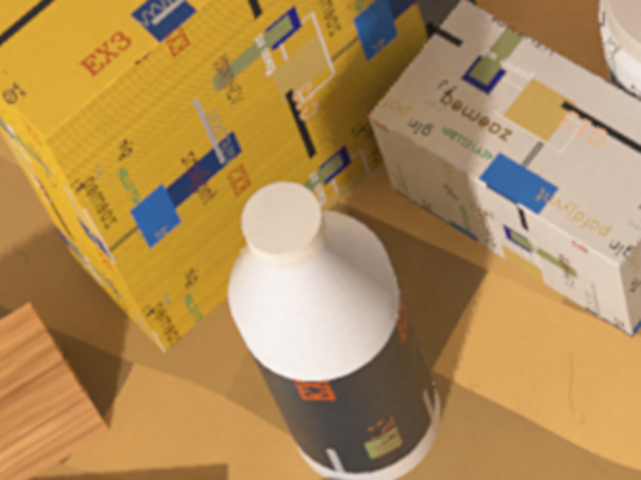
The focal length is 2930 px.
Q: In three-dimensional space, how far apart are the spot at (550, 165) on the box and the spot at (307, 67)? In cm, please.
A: 10.8 cm
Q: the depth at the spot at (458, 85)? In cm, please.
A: 124 cm
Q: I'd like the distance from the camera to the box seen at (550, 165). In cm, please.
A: 121.6 cm
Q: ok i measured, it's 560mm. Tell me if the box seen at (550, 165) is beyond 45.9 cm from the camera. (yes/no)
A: yes
